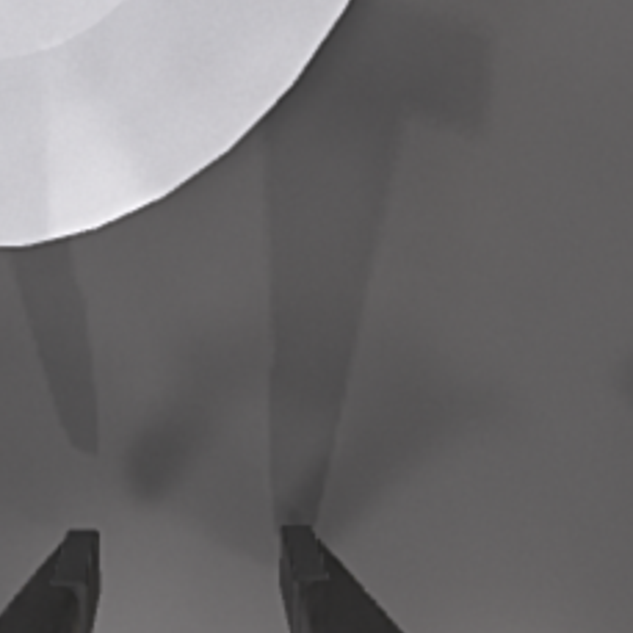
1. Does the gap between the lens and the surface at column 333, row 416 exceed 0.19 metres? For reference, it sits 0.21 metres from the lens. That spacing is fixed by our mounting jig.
yes
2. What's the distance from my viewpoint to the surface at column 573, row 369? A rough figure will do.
~0.2 metres
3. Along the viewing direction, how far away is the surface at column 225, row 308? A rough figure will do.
~0.2 metres
